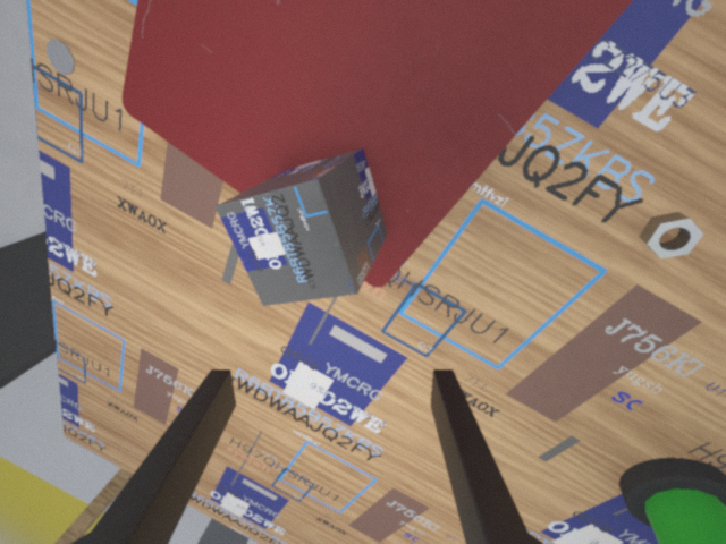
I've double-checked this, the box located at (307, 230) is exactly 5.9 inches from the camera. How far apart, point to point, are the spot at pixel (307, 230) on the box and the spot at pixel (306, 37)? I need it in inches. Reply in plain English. 4.3 inches
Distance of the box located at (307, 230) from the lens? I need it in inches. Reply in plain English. I'll go with the given 5.9 inches.
